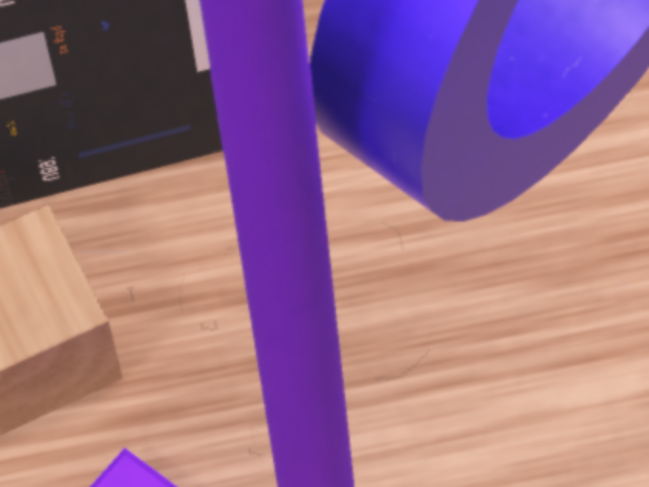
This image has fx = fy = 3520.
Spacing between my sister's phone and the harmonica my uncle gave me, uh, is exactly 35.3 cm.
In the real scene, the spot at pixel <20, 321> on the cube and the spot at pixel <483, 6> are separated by 31.4 cm, point to point.
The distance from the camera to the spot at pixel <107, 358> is 85.9 cm.
